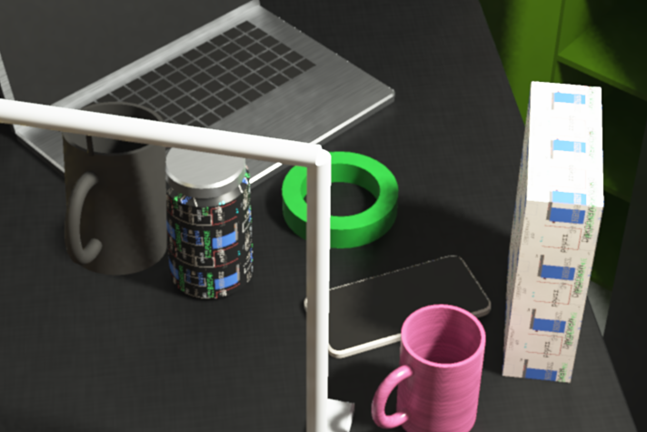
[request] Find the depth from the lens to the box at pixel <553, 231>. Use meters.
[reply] about 1.112 metres
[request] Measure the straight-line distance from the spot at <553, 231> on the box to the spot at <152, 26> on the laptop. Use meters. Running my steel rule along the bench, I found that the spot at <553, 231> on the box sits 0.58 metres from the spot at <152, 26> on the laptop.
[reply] 0.58 metres
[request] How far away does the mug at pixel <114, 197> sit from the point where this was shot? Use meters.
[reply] about 0.969 metres
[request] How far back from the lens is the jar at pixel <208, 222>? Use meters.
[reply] about 1.22 metres
